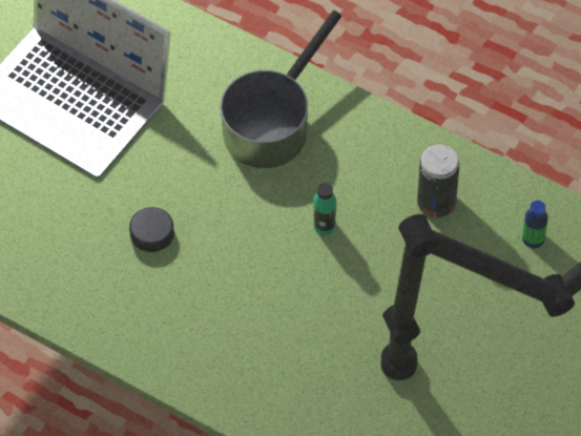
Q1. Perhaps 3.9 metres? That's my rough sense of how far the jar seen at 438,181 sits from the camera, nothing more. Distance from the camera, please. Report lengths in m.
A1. 4.91

